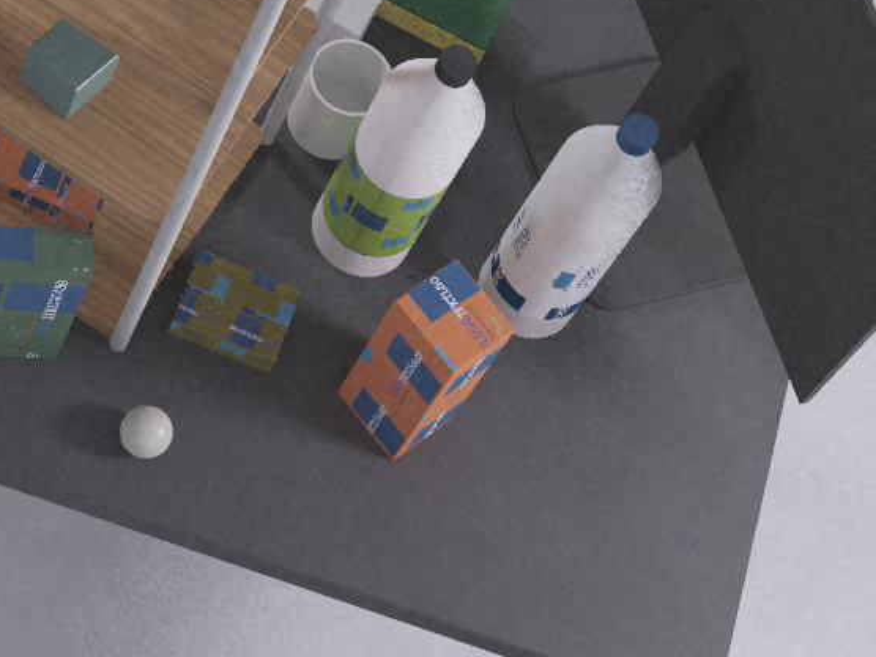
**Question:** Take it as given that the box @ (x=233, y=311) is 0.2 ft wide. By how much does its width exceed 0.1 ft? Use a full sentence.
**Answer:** Going by the figure you gave, it's 0.1 ft.

